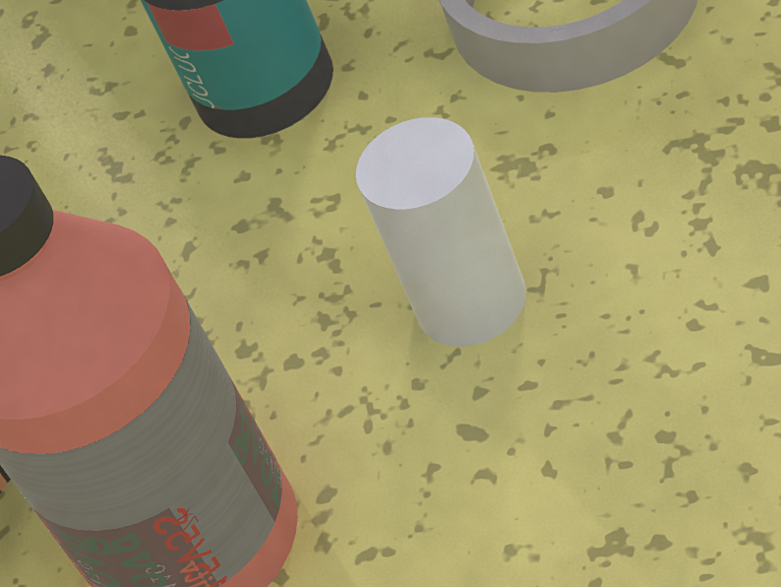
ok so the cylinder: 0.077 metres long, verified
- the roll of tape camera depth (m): 0.725
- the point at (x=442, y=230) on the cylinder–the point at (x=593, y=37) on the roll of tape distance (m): 0.12
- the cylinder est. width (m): 0.036
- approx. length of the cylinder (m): 0.077
